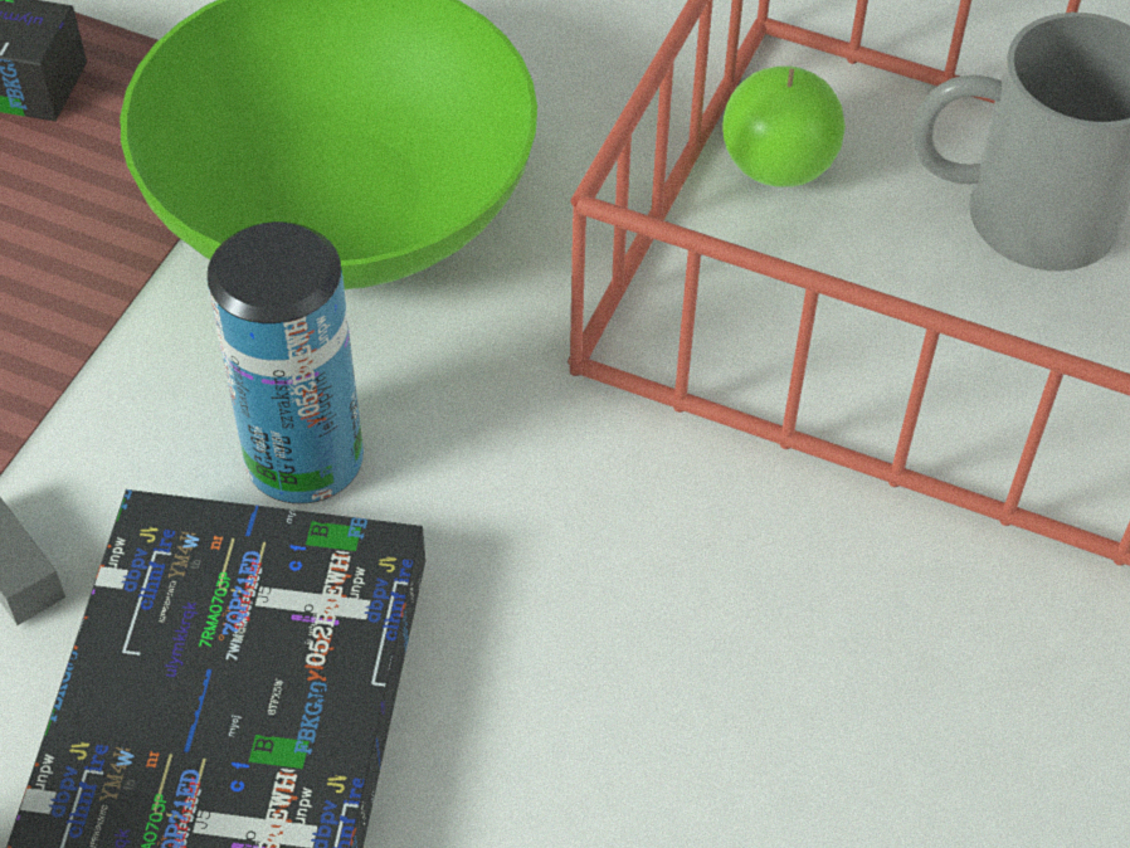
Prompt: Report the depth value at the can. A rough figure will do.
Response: 0.79 m

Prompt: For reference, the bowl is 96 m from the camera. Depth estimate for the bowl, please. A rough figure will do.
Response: That 96 m doesn't fit this picture. I'd estimate 1.01 m.

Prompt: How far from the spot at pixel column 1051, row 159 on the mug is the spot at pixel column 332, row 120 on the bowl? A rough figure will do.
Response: 0.36 m

